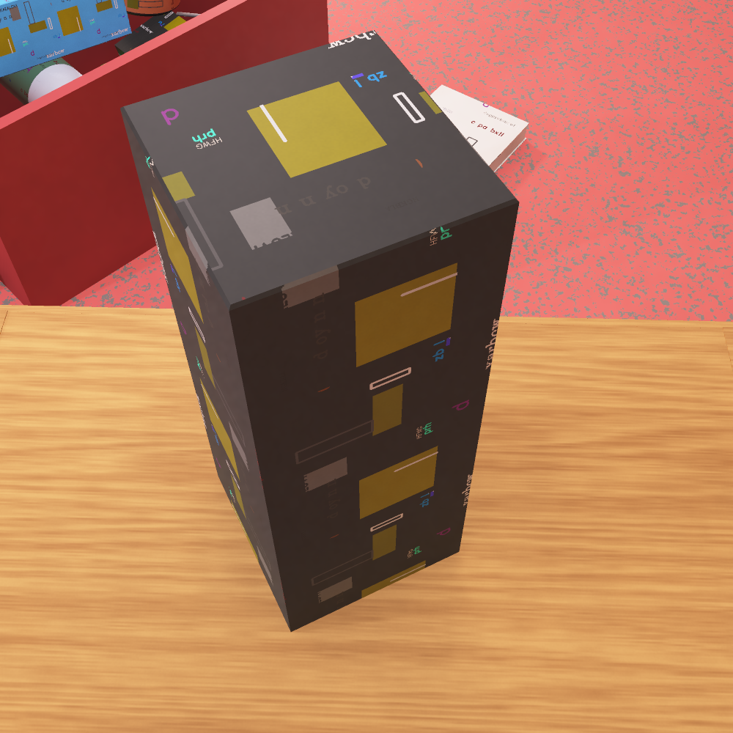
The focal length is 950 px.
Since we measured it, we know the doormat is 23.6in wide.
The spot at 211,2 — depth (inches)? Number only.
44
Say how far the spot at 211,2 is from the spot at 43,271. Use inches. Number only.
16.3
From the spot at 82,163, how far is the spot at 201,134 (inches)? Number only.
27.3
